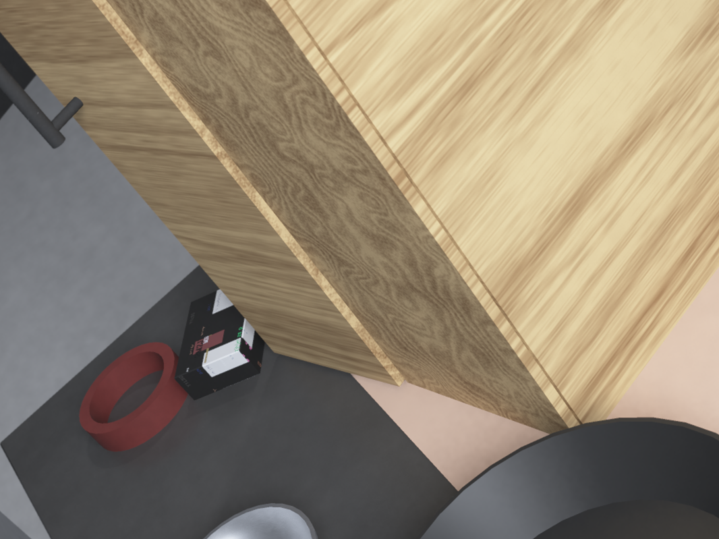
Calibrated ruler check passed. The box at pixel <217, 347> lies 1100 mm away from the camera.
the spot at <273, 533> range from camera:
927 mm
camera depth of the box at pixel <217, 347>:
1100 mm
